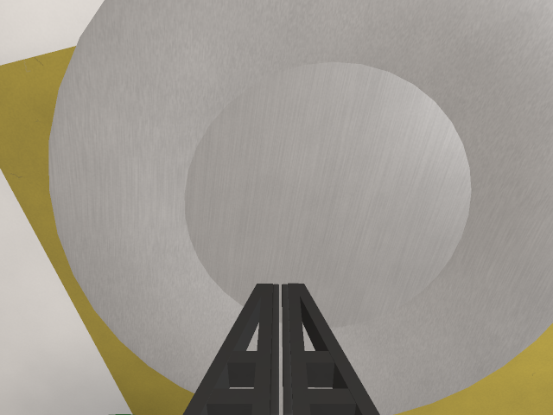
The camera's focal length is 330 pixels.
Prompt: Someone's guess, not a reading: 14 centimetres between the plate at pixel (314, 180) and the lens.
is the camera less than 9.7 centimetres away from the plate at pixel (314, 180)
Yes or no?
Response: no

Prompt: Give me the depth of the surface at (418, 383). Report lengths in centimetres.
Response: about 15.1 centimetres

